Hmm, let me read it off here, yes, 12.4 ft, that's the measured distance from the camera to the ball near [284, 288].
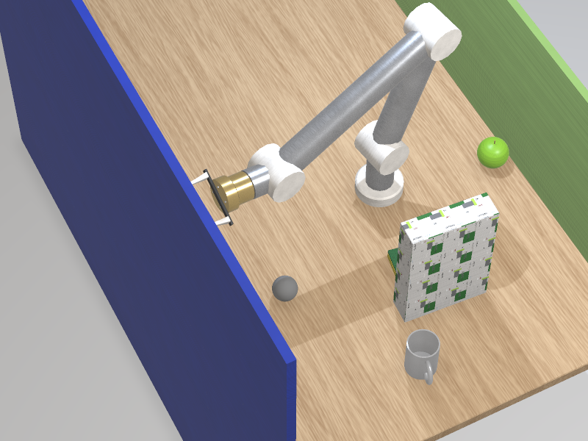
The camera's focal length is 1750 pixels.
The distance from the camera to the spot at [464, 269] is 12.2 ft.
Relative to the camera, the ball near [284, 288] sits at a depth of 12.4 ft.
